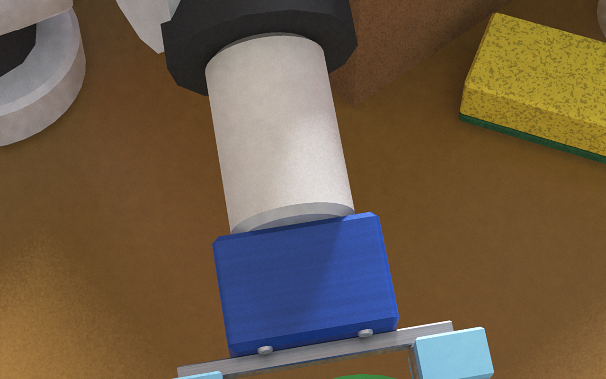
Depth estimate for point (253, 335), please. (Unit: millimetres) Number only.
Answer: 423
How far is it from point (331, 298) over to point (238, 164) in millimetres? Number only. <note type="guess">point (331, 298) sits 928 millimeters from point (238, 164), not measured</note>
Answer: 57
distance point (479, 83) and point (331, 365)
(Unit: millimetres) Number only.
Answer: 193
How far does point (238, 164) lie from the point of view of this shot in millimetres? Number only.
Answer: 440
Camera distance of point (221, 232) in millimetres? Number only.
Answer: 730
